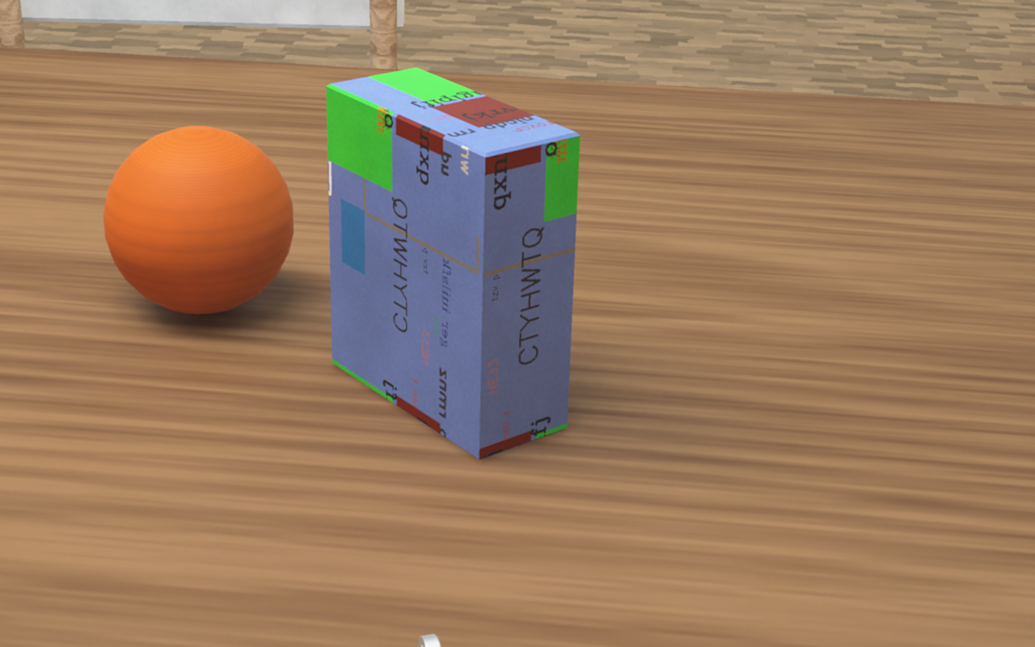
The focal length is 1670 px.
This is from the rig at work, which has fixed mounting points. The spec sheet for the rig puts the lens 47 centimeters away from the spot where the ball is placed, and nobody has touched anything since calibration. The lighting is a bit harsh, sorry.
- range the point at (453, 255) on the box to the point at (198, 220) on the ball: 9.4 centimeters
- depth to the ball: 47 centimeters
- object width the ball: 5.4 centimeters
